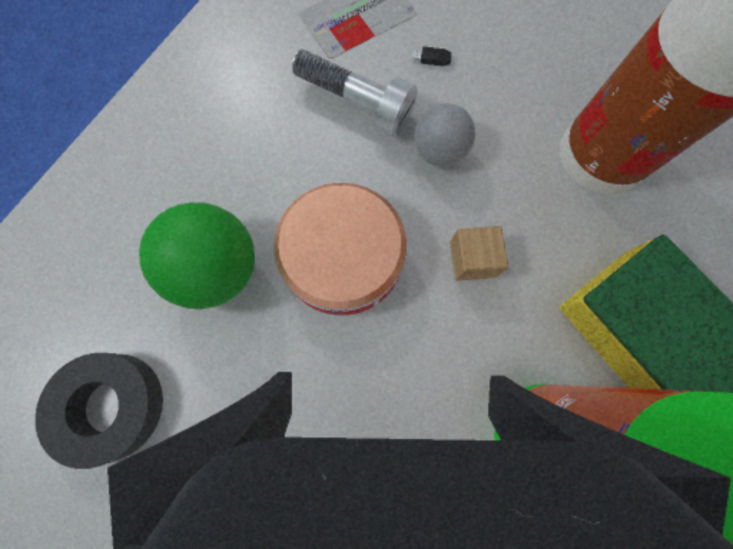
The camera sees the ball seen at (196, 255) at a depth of 22 cm.
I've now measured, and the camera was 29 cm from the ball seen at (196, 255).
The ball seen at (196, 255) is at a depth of 29 cm.
